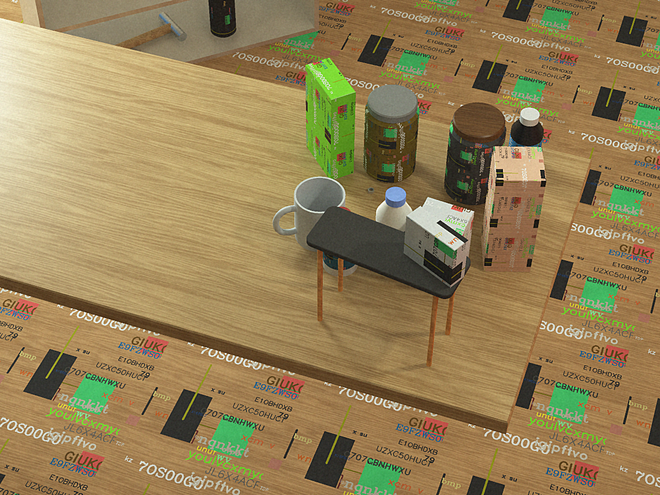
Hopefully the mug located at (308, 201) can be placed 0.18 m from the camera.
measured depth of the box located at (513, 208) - 1.91 m.
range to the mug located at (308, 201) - 2.05 m.
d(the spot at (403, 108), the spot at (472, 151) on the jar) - 0.13 m.
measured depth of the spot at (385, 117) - 2.03 m.
